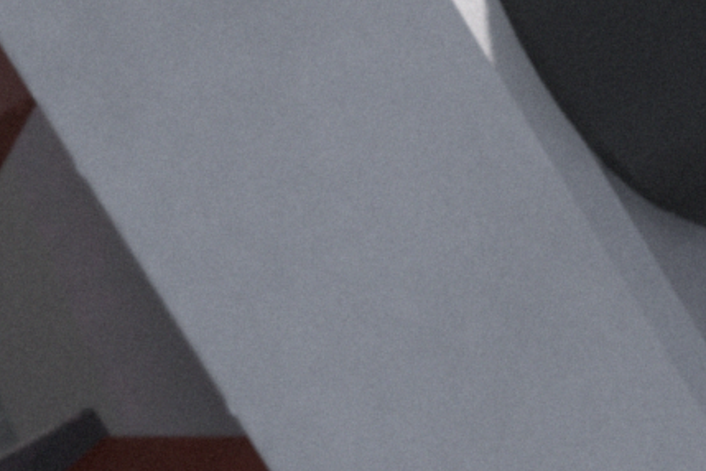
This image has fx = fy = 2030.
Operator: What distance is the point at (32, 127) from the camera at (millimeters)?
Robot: 493 millimeters.
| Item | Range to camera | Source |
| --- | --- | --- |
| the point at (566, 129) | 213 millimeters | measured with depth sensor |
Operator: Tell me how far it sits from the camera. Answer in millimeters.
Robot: 213 millimeters.
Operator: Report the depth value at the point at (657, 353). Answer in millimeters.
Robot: 215 millimeters.
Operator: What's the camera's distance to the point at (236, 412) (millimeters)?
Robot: 241 millimeters.
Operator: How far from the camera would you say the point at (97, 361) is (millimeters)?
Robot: 422 millimeters.
